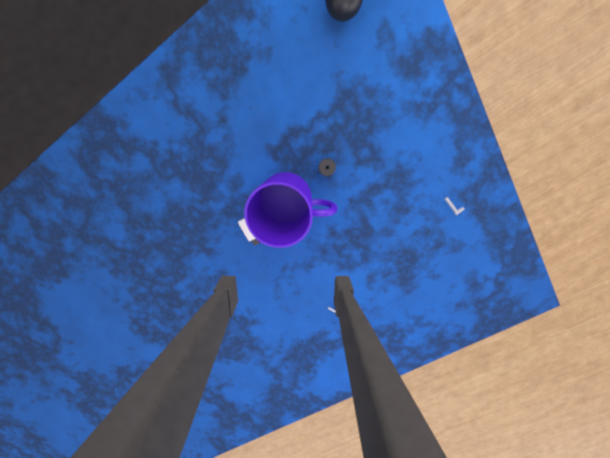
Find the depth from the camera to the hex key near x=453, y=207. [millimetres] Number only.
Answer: 408
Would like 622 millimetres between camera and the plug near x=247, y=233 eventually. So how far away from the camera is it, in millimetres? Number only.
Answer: 424
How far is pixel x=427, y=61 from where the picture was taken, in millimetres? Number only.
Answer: 345
